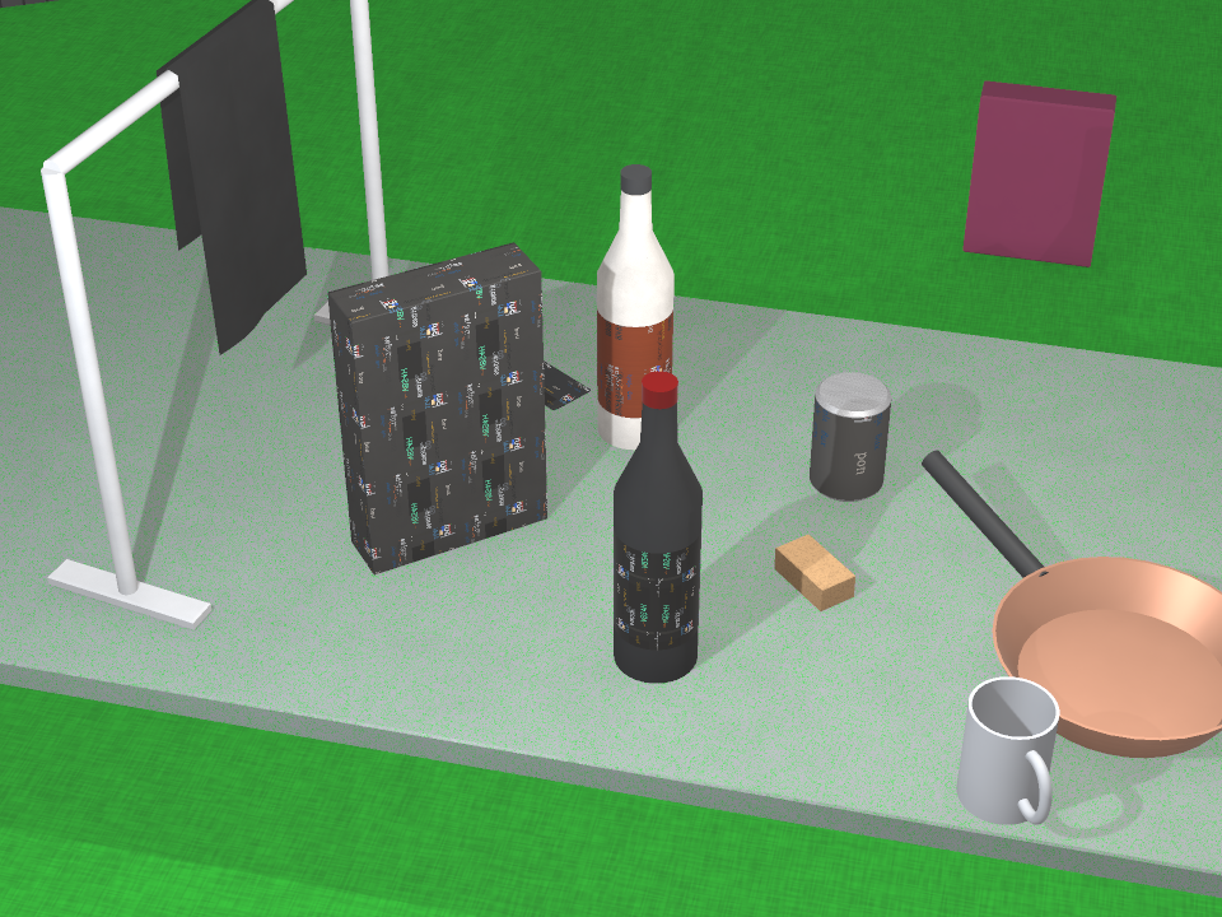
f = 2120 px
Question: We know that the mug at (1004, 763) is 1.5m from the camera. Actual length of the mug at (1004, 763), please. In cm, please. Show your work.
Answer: Distance from the camera = 150.0 cm (your figure)
Edge pixels: (1001, 823), (1014, 678)
Size in pixels = sqrt((1014 - 1001)**2 + (823 - 678)**2) = 146 px
True size = distance from the camera * size in pixels / focal length = 150.0 * 146 / 2120 = 10.3 cm
